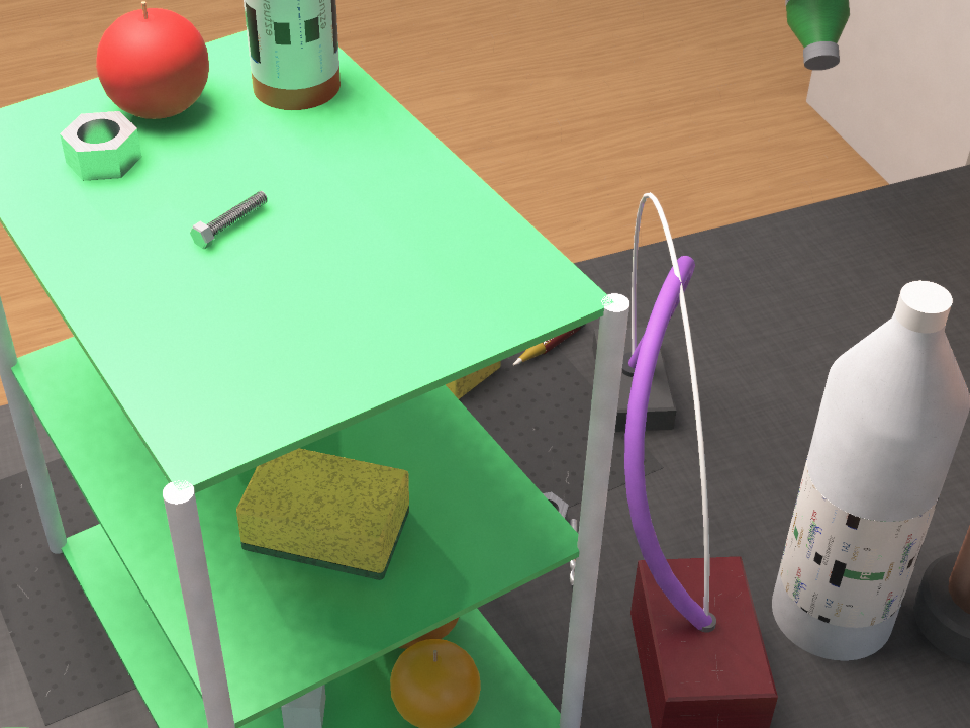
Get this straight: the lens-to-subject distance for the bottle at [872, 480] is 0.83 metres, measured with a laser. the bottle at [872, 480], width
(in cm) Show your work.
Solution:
Distance from the camera = 83.0 cm, as given
Edge pixels: (810, 447), (941, 491)
Size in the image = sqrt((941 - 810)^2 + (491 - 447)^2) = 138 px
Focal length ≈ 1470 px
Physical size = distance from the camera * size in the image / focal length = 83.0 * 138 / 1470 = 7.8 cm
